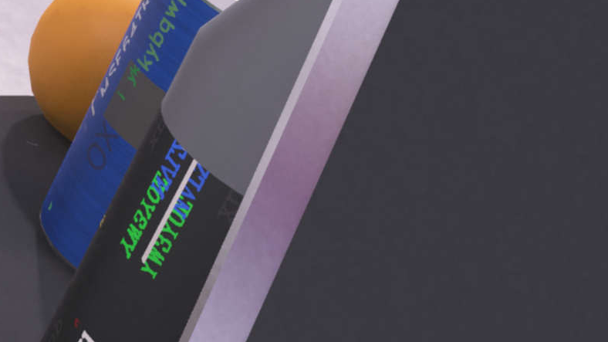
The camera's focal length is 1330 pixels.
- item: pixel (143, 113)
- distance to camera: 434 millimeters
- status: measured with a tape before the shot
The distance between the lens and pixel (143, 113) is 434 millimeters.
